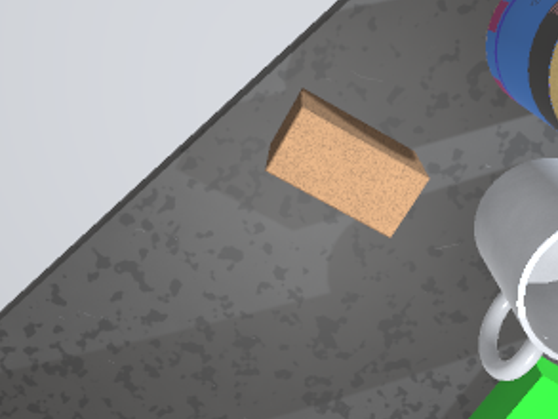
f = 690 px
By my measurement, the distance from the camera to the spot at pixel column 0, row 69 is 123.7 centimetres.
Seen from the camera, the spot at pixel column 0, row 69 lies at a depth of 123.7 centimetres.
